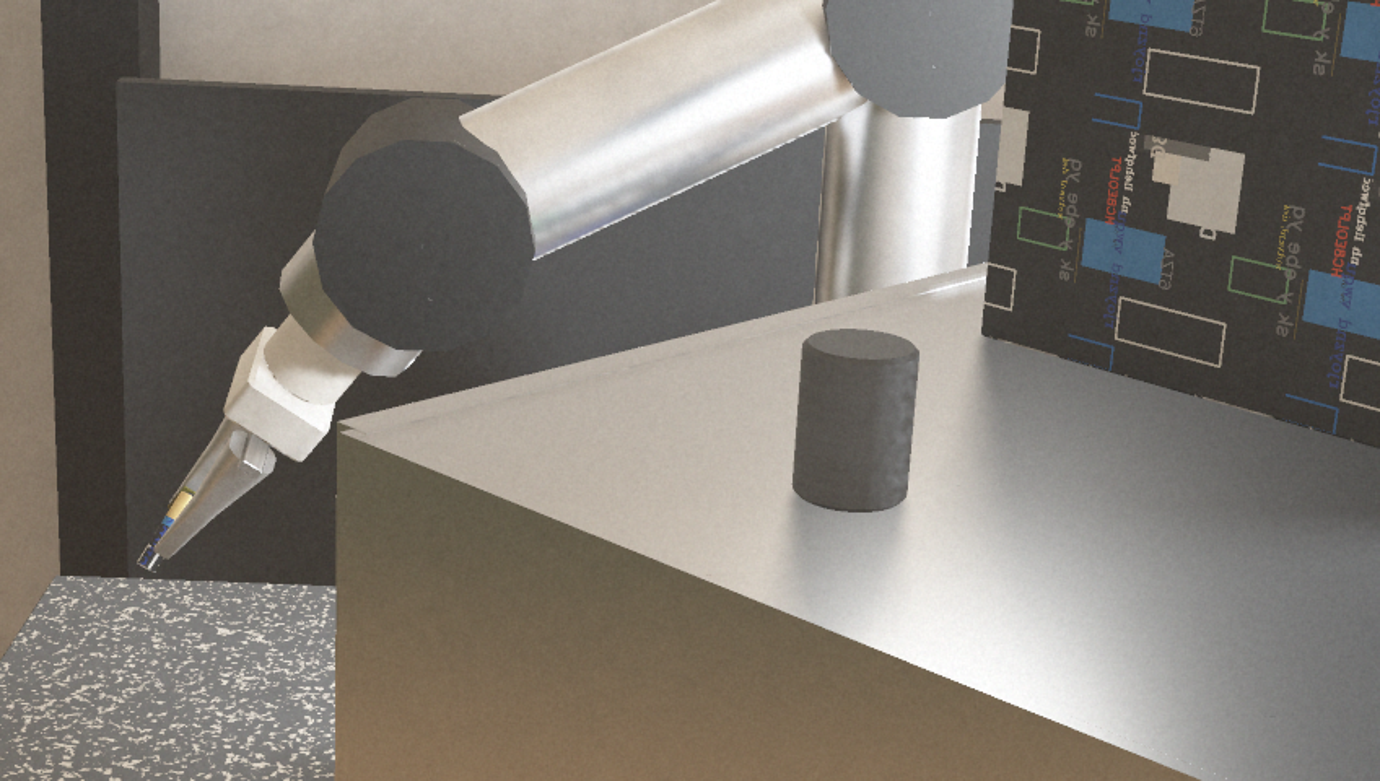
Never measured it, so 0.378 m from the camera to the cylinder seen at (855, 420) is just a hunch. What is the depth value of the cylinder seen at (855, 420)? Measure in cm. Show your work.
Real size ≈ 2.5 cm
Edge pixels: (798, 416), (912, 424)
Apparent size = √((912 − 798)² + (424 − 416)²) = 114 px
Focal length ≈ 2190 px
Distance = focal length × real size ÷ apparent size = 2190 × 2.5 ÷ 114 = 48.0 cm
